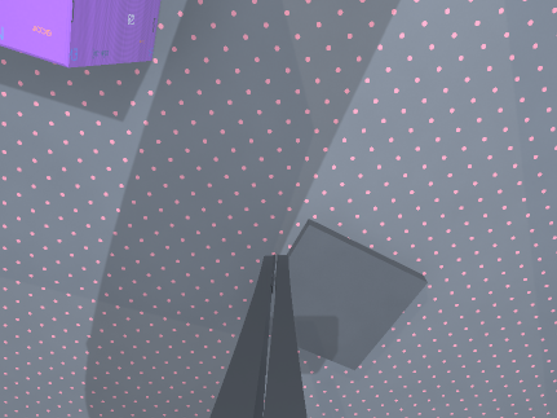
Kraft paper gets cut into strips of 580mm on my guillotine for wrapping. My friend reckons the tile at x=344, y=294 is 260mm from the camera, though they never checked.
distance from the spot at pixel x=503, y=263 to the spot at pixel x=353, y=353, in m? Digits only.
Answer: 0.106
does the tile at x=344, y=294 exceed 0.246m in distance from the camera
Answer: no
